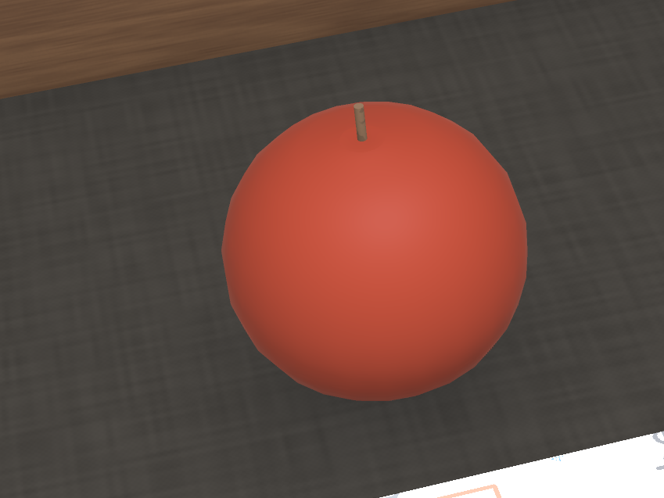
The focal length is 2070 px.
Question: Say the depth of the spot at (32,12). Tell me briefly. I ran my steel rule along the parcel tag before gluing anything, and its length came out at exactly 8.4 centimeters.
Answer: About 67.7 centimeters from the camera.

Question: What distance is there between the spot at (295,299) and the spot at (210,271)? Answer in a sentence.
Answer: It's about 9.5 centimeters.

